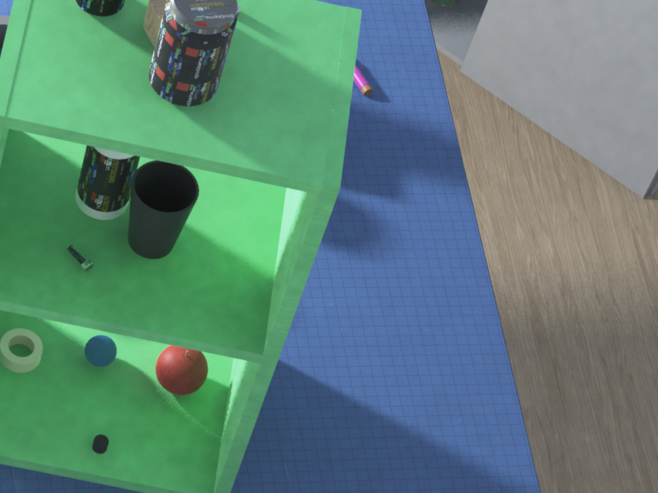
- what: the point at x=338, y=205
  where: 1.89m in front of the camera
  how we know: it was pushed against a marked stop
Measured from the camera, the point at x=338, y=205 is 1.89m away.
